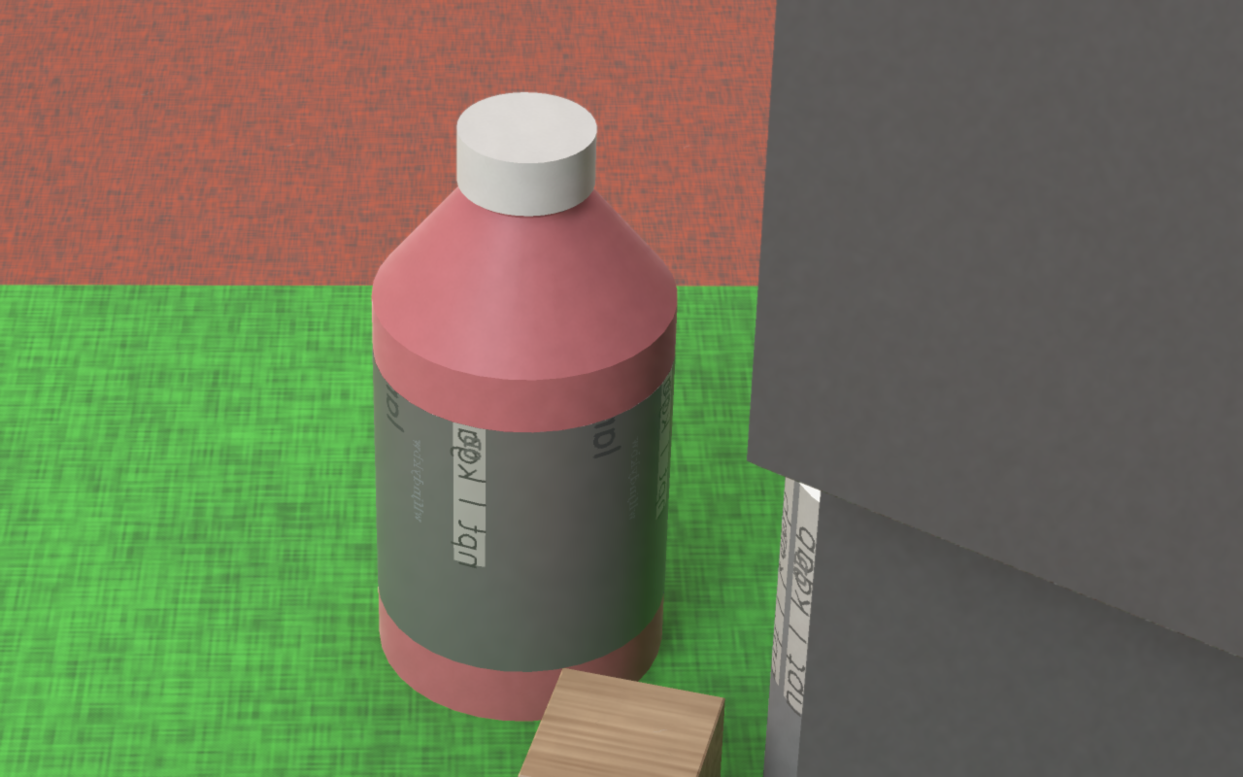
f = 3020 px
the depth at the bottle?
64.9 centimetres

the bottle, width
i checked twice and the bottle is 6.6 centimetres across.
6.6 centimetres

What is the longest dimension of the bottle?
14.6 centimetres

